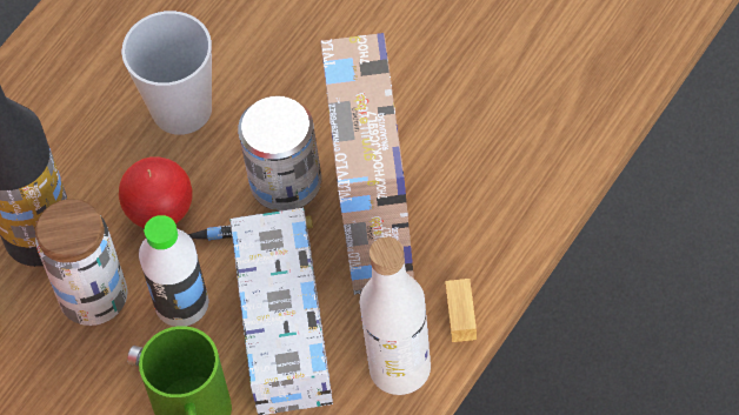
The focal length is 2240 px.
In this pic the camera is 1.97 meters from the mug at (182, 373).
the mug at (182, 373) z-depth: 1.97 meters
